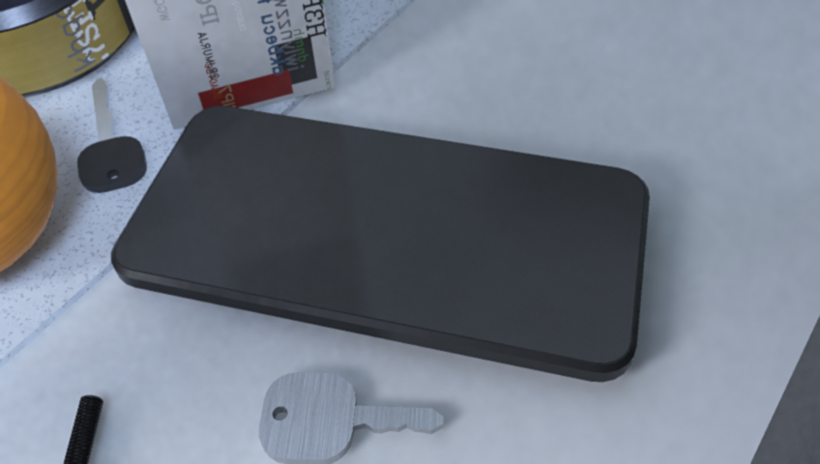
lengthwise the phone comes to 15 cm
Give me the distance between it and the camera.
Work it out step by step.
True span = 15.0 cm (as stated)
Endpoints: (153, 181), (641, 282)
Apparent span = √((641 - 153)² + (282 - 181)²) = 498 px
Focal length ≈ 780 px
Distance from the camera = focal length · true span / apparent span = 780 · 15.0 / 498 = 23.5 cm
